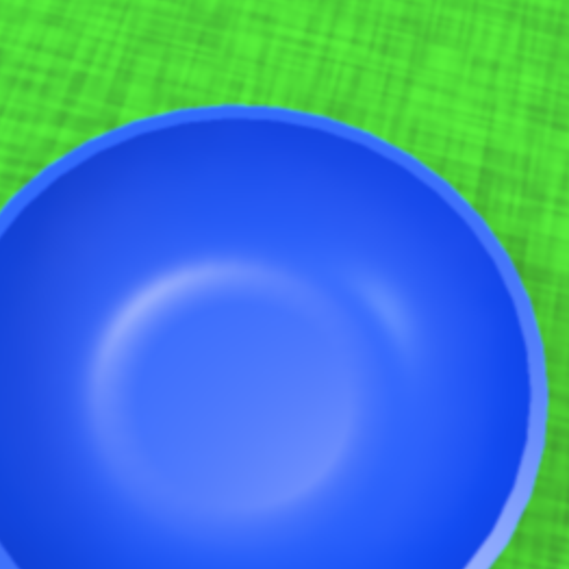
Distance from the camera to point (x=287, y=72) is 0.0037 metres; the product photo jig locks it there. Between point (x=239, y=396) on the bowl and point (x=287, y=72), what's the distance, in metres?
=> ~0.082 metres
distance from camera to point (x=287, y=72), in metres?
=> It looks closer to 0.222 metres, so I'd double-check that 0.0037 metres.
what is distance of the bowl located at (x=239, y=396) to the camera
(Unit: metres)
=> ~0.184 metres
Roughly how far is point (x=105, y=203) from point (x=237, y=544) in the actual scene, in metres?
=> ~0.071 metres
